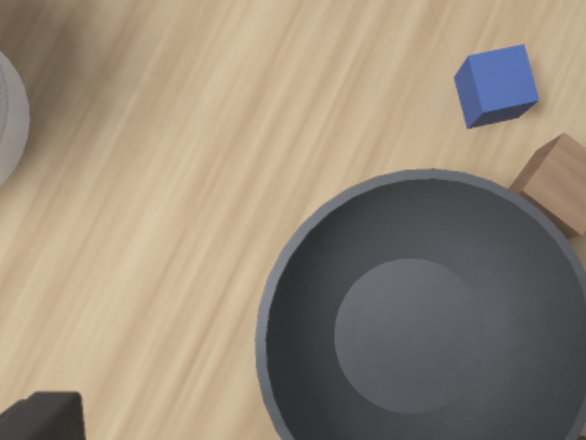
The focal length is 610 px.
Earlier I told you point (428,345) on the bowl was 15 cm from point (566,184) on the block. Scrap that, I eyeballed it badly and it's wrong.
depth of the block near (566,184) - 19 cm
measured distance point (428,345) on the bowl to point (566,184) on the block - 7 cm
